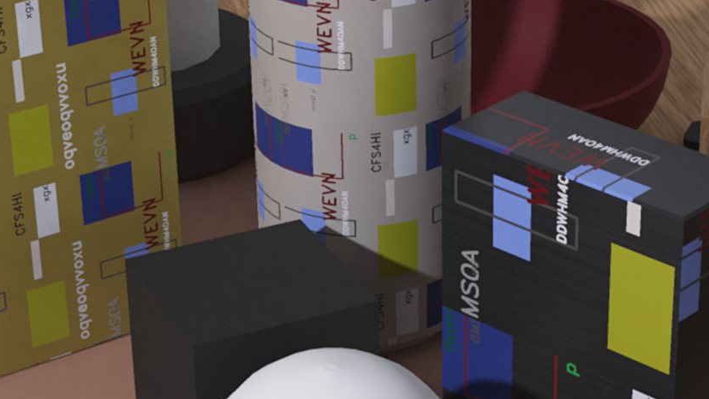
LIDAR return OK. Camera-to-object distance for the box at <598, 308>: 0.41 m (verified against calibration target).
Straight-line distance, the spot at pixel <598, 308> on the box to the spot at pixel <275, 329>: 0.06 m.
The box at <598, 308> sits 0.41 m from the camera.
